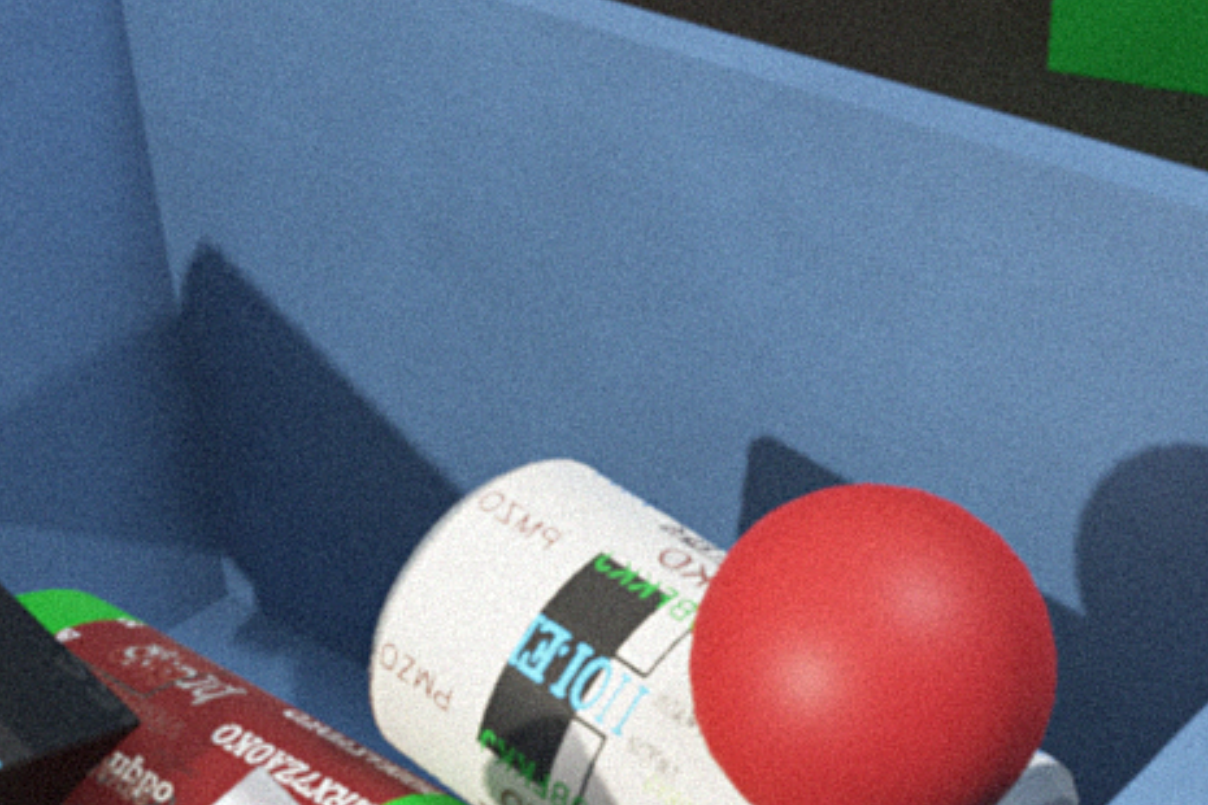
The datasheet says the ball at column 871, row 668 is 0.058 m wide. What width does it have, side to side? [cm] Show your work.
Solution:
True span = 5.8 cm, as given
No estimate is needed, so the answer is 5.8 cm.
